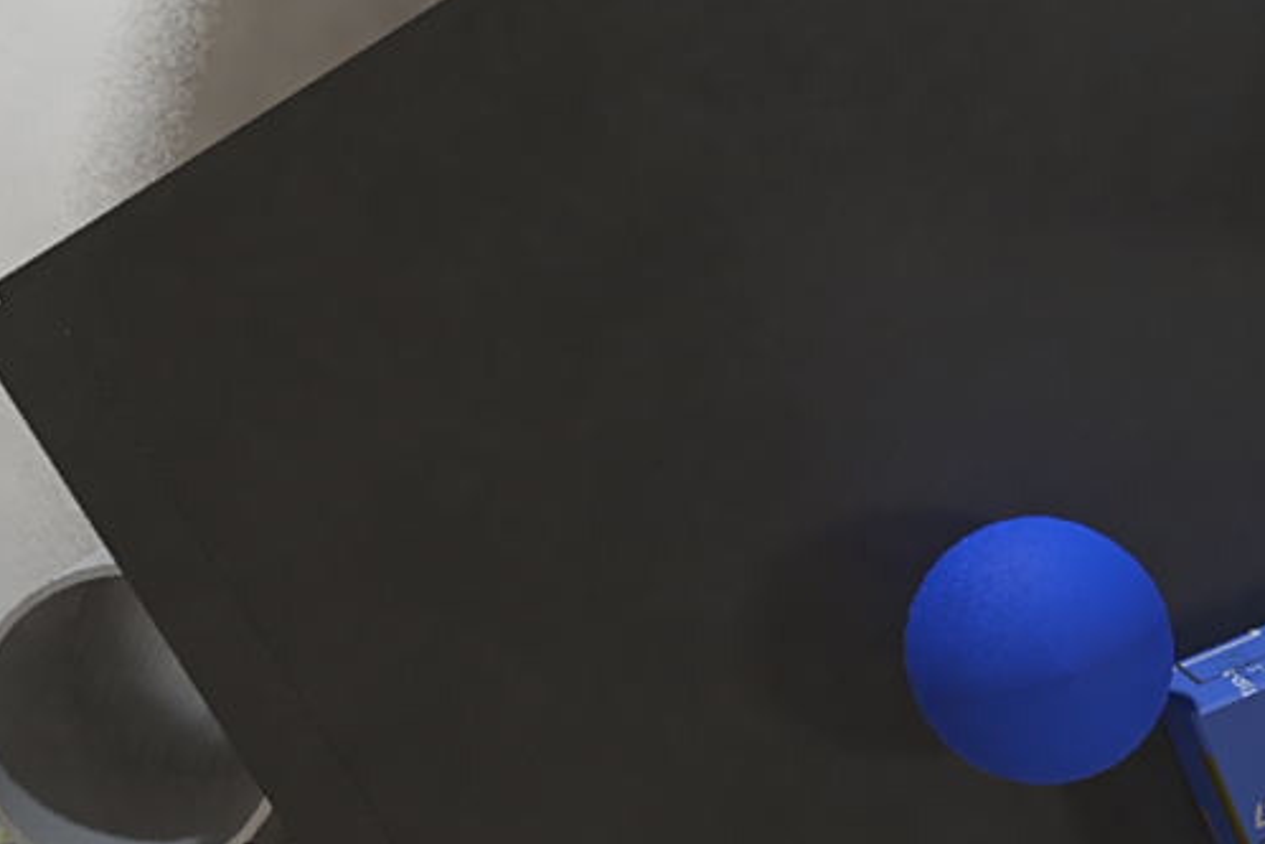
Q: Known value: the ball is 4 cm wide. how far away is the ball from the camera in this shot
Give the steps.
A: True size = 4.0 cm (as stated)
Endpoints: (905, 650), (1172, 650)
Size in pixels = 1172 - 905 = 267 px
Focal length ≈ 2080 px
Distance = focal length · true size / size in pixels = 2080 · 4.0 / 267 = 31.2 cm
